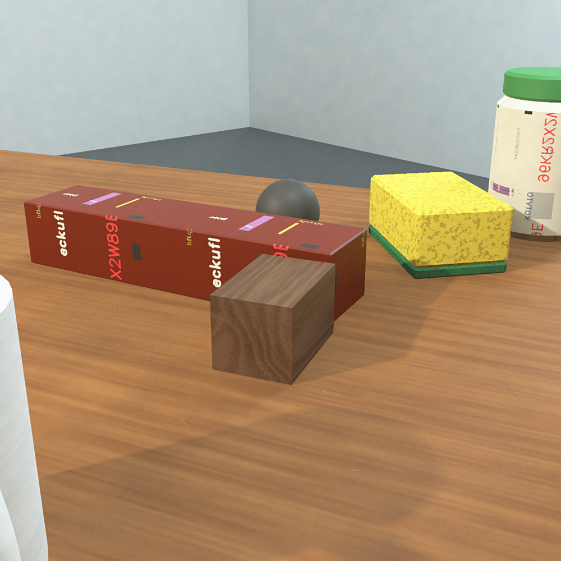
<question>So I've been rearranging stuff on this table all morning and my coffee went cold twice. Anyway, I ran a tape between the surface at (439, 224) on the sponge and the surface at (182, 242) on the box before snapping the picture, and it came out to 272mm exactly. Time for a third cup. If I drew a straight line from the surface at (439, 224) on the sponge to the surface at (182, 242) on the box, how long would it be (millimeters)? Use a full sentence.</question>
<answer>Between the surface at (439, 224) on the sponge and the surface at (182, 242) on the box, the distance is 272mm.</answer>
